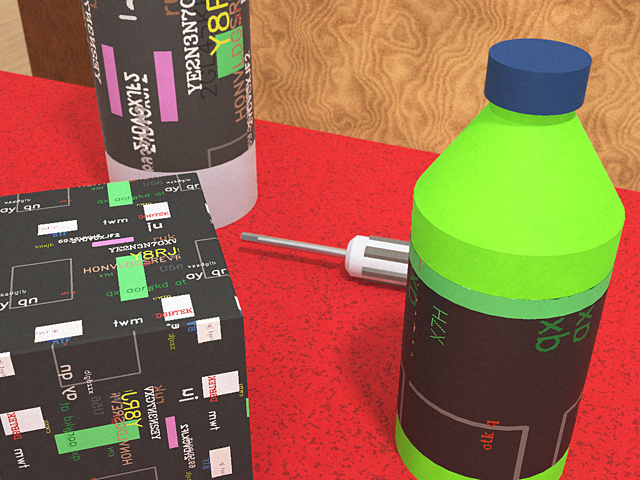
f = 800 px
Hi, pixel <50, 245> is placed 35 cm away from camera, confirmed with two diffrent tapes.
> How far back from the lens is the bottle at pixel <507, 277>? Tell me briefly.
31.3 cm from the camera.
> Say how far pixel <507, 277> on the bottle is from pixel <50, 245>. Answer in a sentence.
I get 19.5 cm.
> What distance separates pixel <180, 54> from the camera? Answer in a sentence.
It's 51.8 cm away.
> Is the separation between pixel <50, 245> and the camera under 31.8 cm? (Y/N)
N
